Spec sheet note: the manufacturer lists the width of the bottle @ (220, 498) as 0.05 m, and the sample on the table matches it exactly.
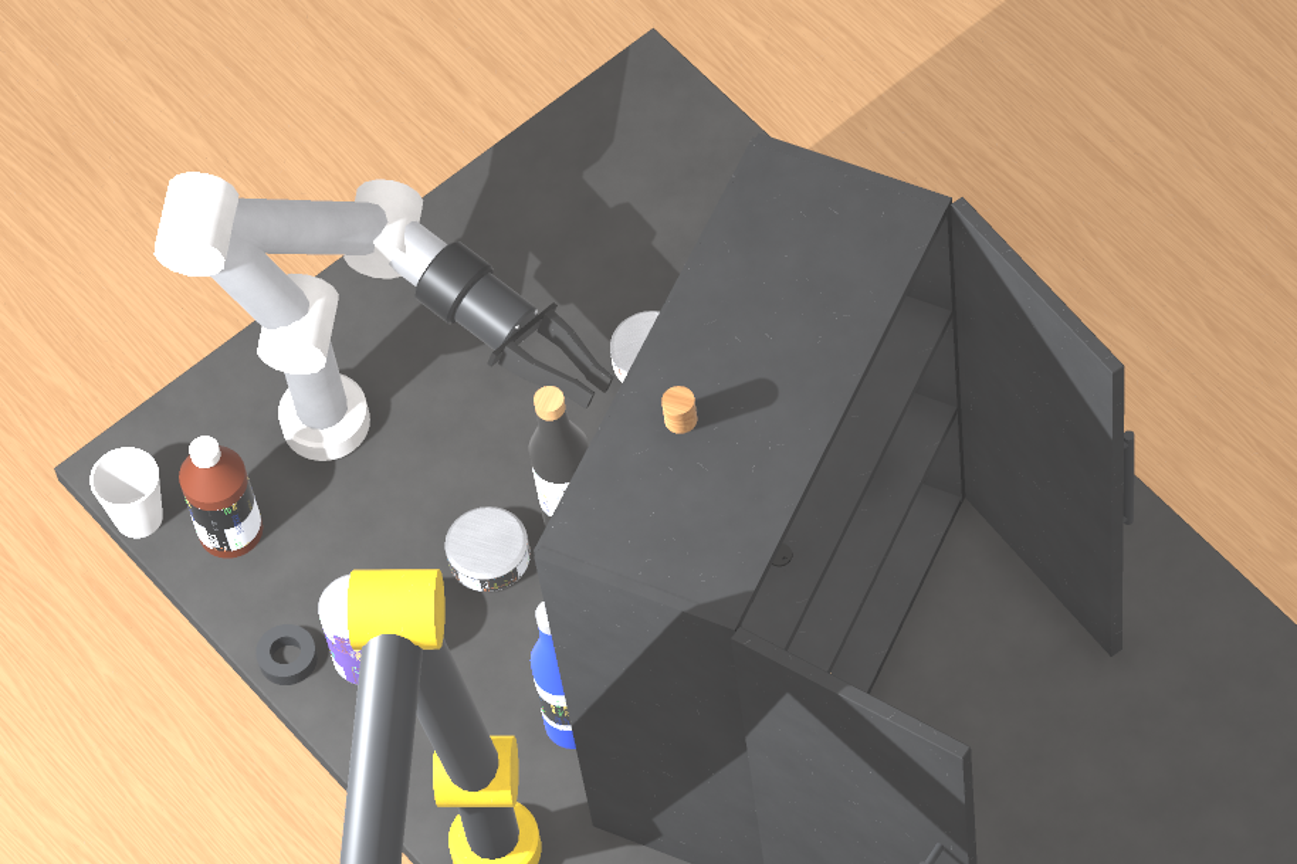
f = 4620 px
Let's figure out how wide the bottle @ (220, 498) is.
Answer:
0.05 m.
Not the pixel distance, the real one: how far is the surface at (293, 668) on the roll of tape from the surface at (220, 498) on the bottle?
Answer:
0.15 m.
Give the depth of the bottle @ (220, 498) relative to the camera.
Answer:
3.63 m.
